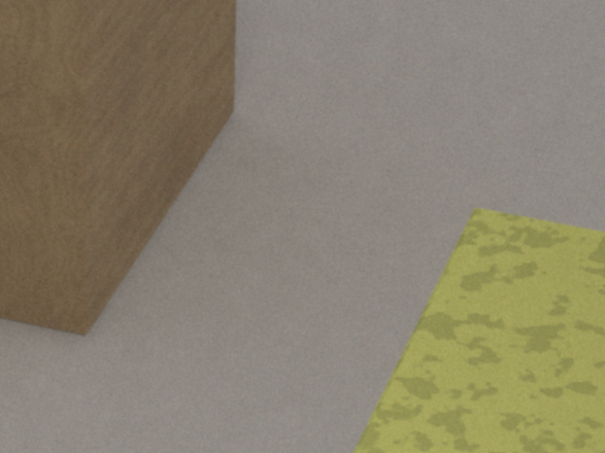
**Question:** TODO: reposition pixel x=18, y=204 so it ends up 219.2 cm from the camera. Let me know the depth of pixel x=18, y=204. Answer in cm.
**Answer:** 254.5 cm

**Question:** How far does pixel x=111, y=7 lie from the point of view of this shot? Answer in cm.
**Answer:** 249.3 cm

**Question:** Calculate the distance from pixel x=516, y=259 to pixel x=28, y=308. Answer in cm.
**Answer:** 147.3 cm

